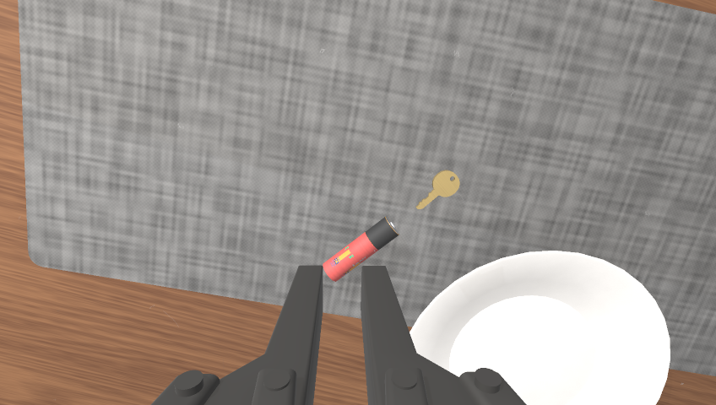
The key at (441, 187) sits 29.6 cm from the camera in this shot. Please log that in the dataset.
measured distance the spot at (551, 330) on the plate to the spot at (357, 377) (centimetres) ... 18.9
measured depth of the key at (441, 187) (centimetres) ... 29.6
